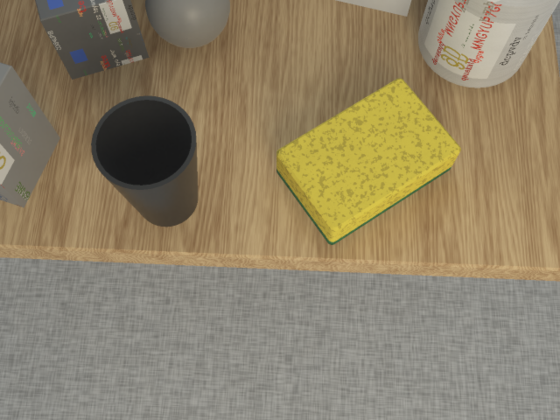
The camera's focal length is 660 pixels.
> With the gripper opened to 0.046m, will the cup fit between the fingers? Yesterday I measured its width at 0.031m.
yes
